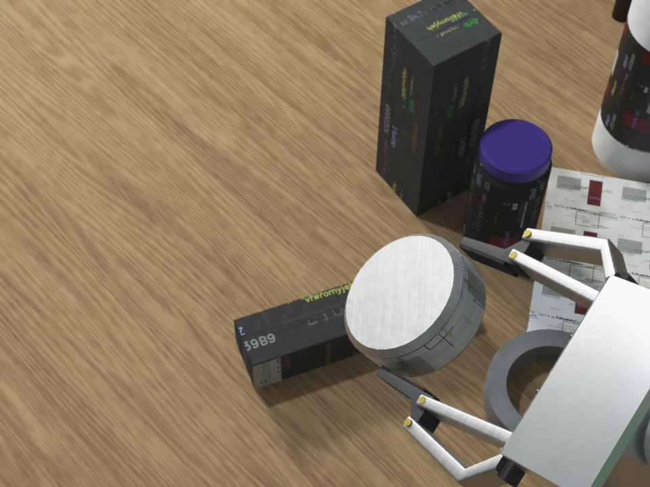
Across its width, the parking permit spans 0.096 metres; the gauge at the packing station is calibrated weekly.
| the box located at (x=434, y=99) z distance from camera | 0.932 metres. |
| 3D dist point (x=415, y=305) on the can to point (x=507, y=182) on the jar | 0.273 metres. |
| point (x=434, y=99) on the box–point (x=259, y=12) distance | 0.336 metres. |
